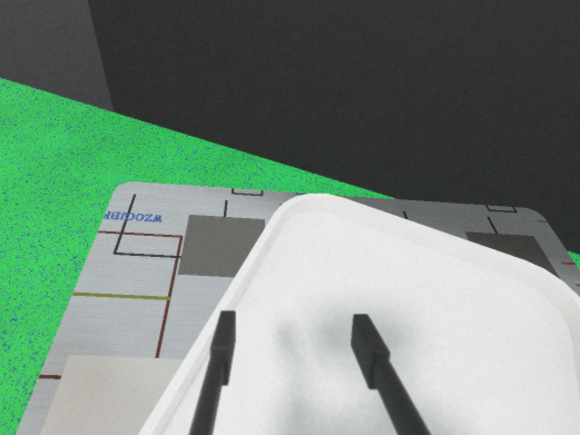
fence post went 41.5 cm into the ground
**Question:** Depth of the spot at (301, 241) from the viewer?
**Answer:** Around 29 cm.

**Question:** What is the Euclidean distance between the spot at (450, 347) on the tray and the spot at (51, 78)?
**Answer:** Around 196.2 cm.

